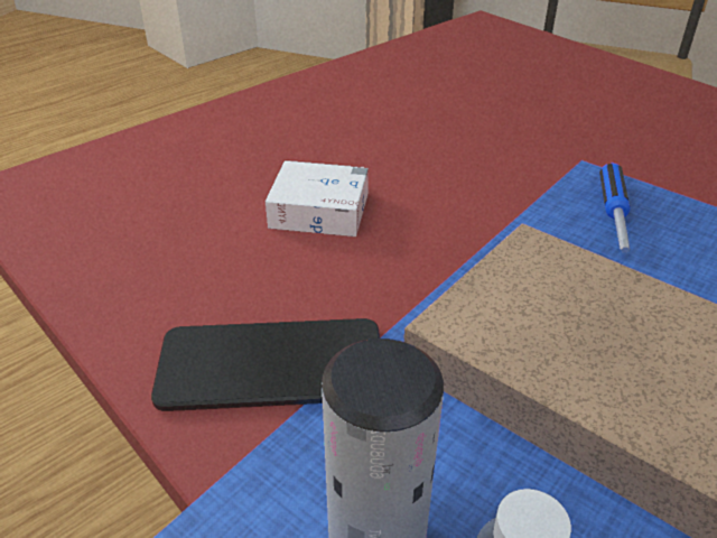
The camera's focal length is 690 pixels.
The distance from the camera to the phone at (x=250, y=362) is 47.3 cm.
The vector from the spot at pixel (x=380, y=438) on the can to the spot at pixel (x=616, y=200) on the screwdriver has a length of 41.8 cm.
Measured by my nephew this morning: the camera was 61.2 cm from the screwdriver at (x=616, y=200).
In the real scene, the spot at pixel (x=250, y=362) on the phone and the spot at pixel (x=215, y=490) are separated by 9.6 cm, point to point.
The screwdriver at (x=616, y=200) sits 61.2 cm from the camera.
